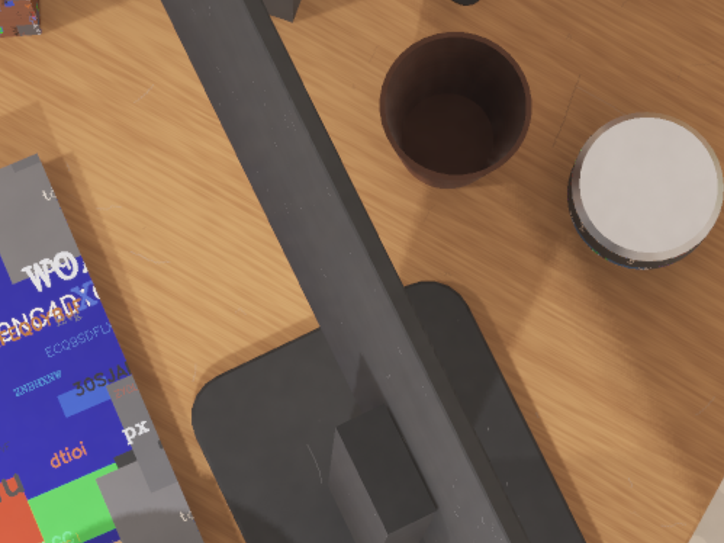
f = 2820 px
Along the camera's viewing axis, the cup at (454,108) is 1.61 m out.
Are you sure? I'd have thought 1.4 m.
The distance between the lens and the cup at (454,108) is 1.61 m.
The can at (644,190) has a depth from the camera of 1.57 m.
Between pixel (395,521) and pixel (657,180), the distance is 0.36 m.
